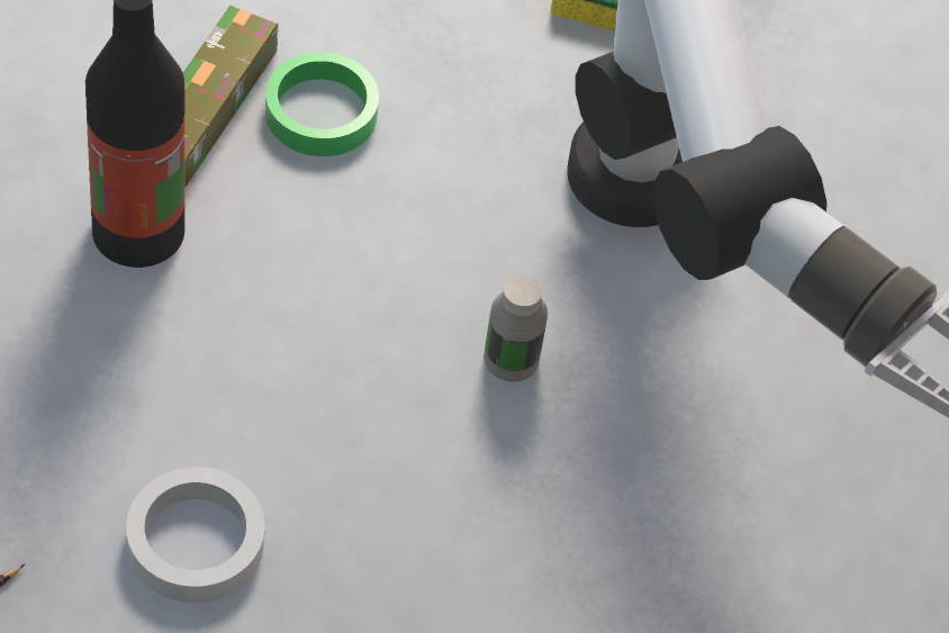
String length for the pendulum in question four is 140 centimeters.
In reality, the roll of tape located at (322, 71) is 10 centimeters wide.
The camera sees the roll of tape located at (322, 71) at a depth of 225 centimeters.
